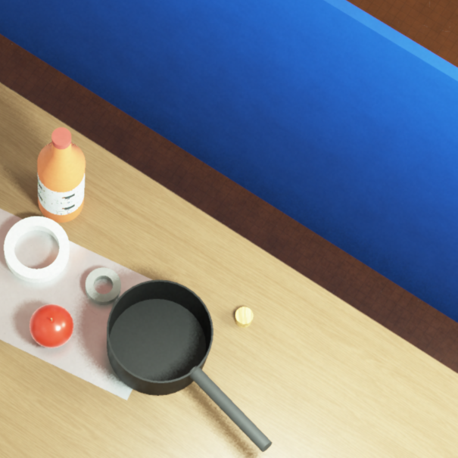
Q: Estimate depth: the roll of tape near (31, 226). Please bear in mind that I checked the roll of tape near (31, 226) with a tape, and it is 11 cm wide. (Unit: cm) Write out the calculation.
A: Real size ~ 11.0 cm (your figure)
Edge pixels: (4, 249), (69, 249)
Apparent size = 69 - 4 = 65 px
Focal length ~ 1980 px
Depth = focal length * real size / apparent size = 1980 * 11.0 / 65 = 335.1 cm
